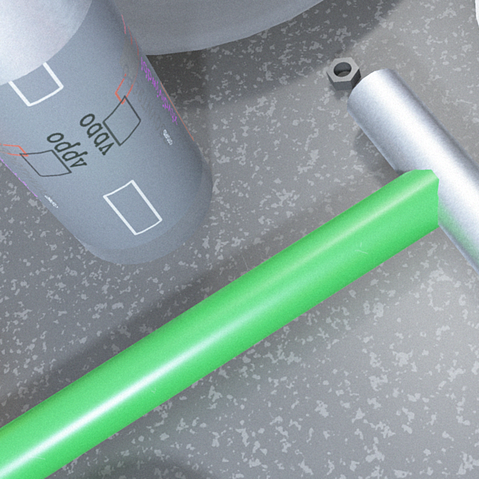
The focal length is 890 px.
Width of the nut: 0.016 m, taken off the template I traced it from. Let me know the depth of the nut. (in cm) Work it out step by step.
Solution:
Actual span ≈ 1.6 cm, as given
Opposite edges: (328, 77), (359, 70)
Span in the image = √((359 - 328)² + (77 - 70)²) = 32 px
Distance from the camera = focal length × actual span / span in the image = 890 × 1.6 / 32 = 44.5 cm
